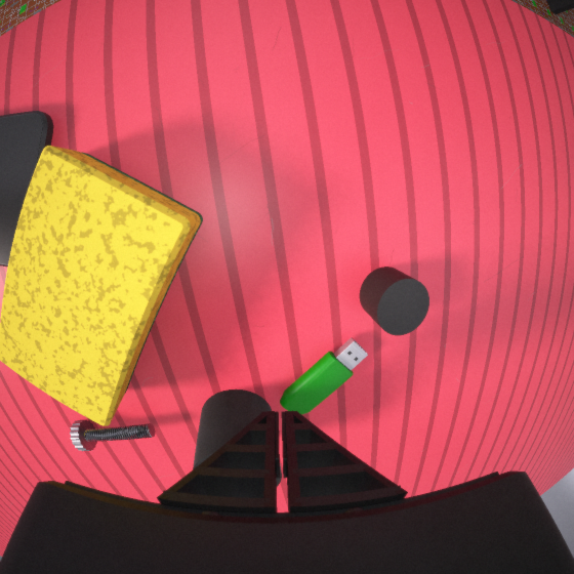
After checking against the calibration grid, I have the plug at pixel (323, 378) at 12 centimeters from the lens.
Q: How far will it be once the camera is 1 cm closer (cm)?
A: 11 cm.
